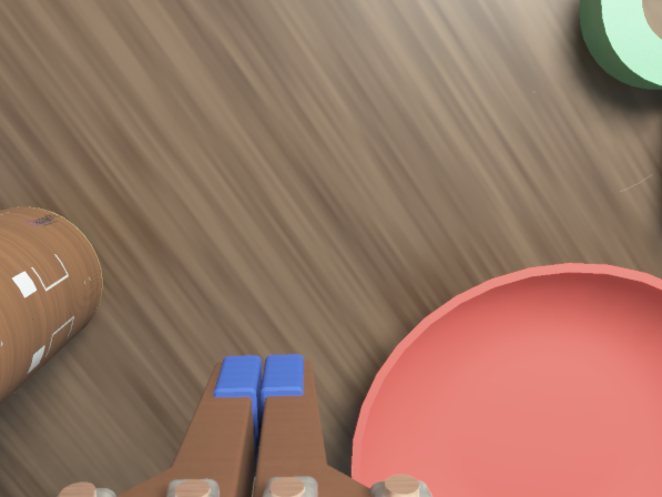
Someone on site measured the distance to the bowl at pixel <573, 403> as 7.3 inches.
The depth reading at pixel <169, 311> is 7.2 inches.
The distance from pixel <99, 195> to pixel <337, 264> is 2.6 inches.
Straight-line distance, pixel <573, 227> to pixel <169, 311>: 4.4 inches.
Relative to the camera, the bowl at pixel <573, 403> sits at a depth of 7.3 inches.
